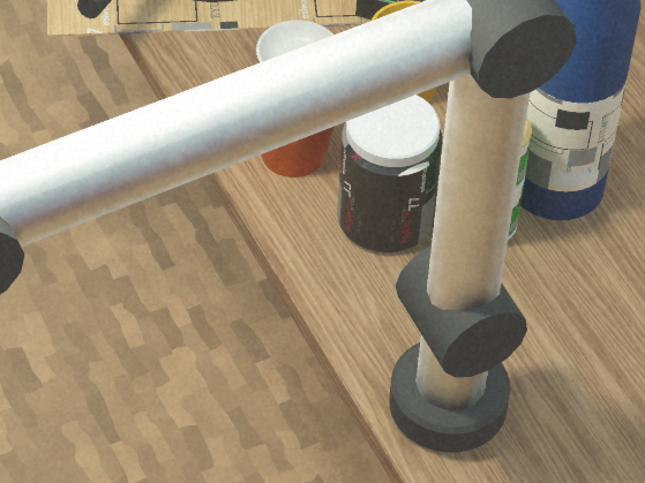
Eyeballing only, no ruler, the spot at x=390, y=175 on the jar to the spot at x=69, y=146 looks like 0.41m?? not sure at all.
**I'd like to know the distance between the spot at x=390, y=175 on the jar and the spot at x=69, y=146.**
0.5m

